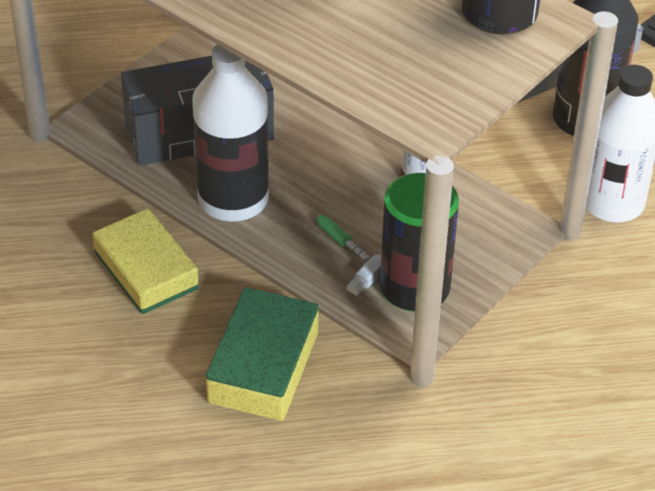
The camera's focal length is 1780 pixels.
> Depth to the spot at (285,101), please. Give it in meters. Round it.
Approx. 1.8 m
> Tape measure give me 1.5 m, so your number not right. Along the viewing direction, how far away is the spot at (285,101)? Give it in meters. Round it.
1.5 m
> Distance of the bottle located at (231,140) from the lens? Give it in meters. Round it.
Approx. 1.3 m
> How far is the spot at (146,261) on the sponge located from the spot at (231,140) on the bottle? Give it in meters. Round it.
Approx. 0.1 m
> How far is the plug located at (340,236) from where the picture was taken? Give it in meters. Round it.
Approx. 1.4 m
